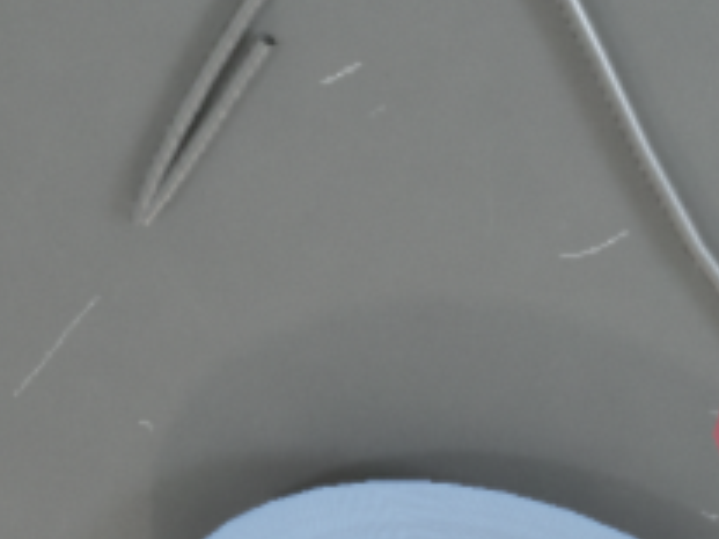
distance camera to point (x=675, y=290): 331 mm.
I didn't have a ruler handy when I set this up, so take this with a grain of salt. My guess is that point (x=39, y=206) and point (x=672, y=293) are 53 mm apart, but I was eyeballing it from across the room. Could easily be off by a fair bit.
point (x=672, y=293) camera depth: 332 mm.
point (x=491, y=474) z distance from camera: 378 mm.
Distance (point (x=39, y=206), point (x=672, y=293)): 177 mm.
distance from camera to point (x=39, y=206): 355 mm.
